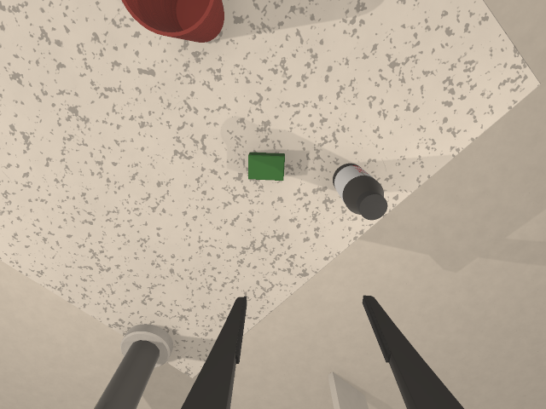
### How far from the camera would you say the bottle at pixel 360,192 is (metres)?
Estimated at 0.313m.

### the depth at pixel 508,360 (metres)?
Roughly 1.582m from the viewpoint.

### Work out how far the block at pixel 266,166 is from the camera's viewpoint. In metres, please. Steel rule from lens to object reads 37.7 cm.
The camera is 0.377m from the block at pixel 266,166.

